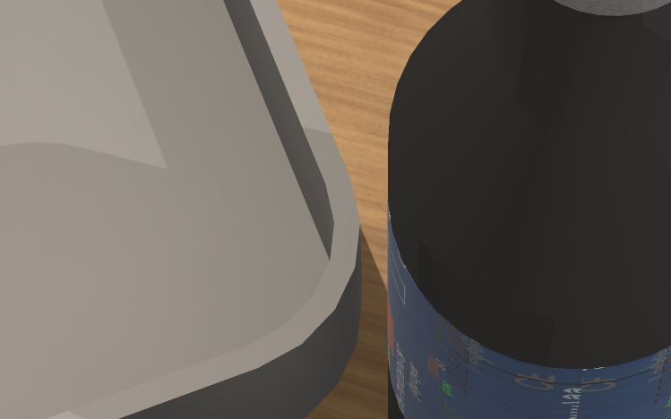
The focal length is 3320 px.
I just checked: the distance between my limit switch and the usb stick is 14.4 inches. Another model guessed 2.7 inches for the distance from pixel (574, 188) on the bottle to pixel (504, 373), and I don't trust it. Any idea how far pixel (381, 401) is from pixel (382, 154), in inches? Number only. 2.1
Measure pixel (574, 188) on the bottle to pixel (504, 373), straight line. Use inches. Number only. 2.4
